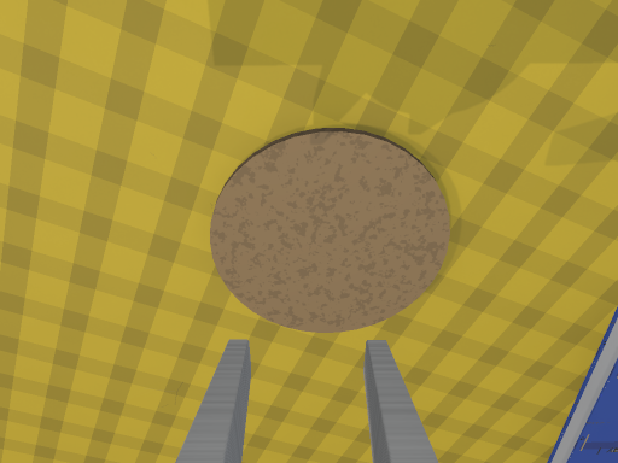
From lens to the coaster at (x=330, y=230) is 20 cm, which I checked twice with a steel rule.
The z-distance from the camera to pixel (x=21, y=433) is 28 cm.
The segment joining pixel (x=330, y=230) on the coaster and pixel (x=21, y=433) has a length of 24 cm.
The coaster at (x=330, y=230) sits 20 cm from the camera.
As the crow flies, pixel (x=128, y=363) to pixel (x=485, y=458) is 24 cm.
